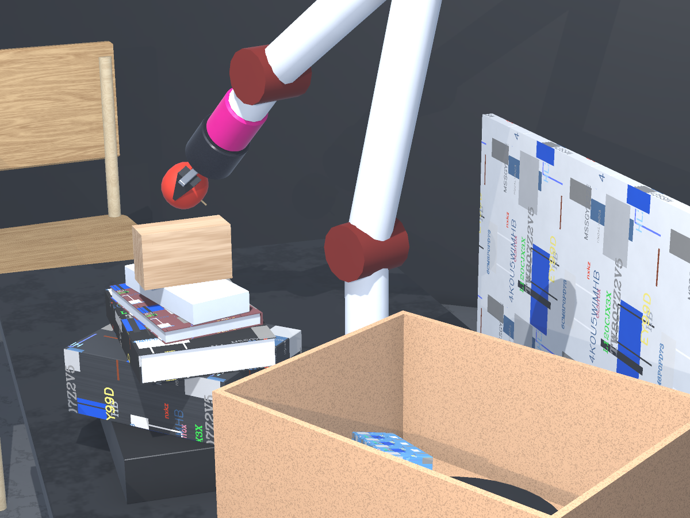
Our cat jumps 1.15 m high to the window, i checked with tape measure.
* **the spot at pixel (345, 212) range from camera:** 3.82 m
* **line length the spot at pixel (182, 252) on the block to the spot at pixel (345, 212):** 2.32 m
